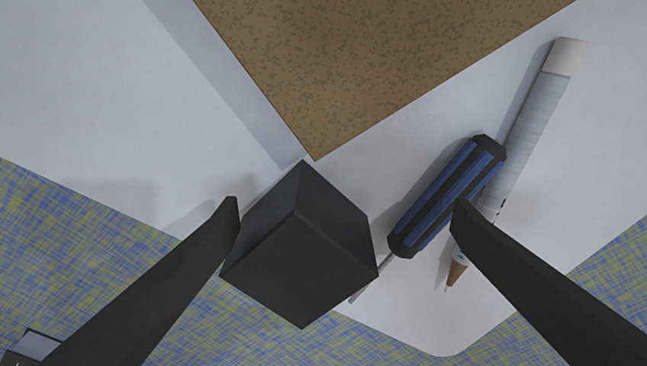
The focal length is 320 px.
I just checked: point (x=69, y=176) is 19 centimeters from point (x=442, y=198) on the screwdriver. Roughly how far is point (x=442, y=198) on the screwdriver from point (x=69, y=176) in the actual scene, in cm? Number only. 19
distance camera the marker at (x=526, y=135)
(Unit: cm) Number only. 14.4
